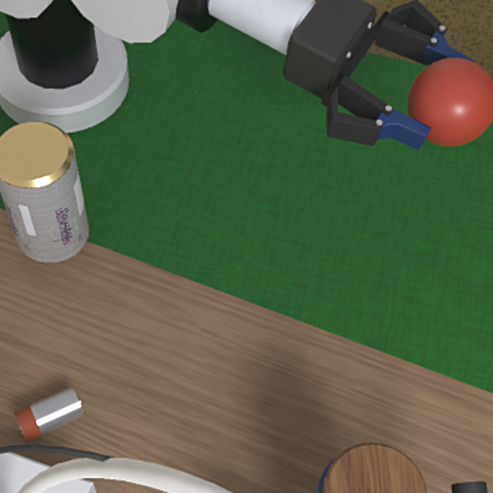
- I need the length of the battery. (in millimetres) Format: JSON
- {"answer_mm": 50}
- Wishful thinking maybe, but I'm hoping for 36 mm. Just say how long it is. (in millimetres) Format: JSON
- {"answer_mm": 50}
